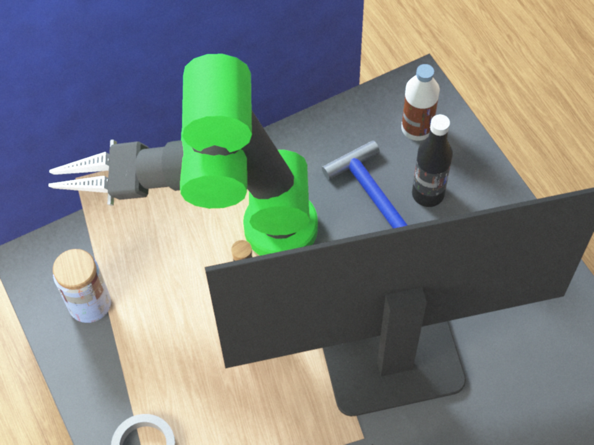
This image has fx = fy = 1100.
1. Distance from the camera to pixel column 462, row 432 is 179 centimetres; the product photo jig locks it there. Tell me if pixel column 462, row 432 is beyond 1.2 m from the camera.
Yep
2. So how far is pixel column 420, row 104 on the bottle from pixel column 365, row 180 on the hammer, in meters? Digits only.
0.17
